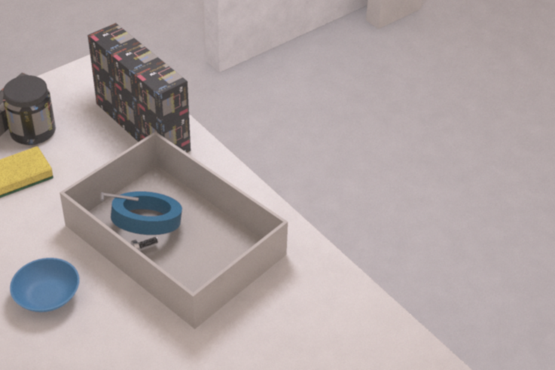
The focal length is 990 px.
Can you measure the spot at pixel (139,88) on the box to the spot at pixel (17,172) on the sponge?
About 0.25 meters.
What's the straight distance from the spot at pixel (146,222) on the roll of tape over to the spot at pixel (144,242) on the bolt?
It comes to 0.04 meters.
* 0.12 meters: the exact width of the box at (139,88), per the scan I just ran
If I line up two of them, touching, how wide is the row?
It works out to 0.24 meters.
